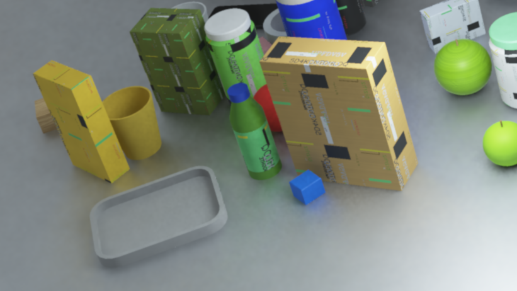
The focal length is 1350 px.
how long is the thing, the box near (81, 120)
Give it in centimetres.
Looks like 20 cm.
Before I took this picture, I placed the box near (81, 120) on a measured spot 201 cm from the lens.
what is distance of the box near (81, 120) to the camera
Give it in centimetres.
The depth is 201 cm.
